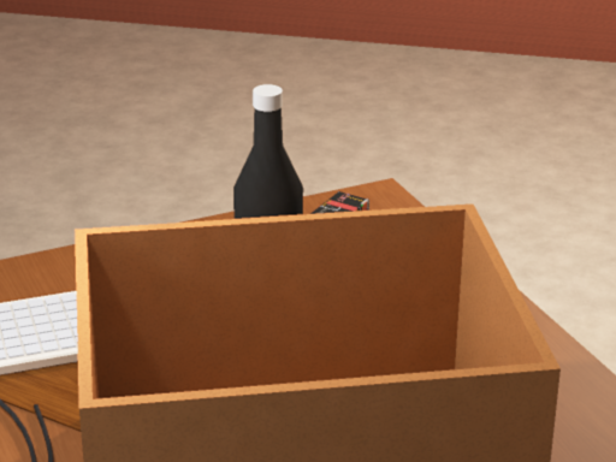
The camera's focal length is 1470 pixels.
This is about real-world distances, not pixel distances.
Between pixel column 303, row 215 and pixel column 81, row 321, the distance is 0.3 meters.
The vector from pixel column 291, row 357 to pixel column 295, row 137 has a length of 2.1 meters.
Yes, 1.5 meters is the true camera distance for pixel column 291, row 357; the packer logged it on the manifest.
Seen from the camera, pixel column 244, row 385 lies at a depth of 1.5 meters.
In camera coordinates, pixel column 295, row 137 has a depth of 3.5 meters.
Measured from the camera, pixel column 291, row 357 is 1.5 meters away.
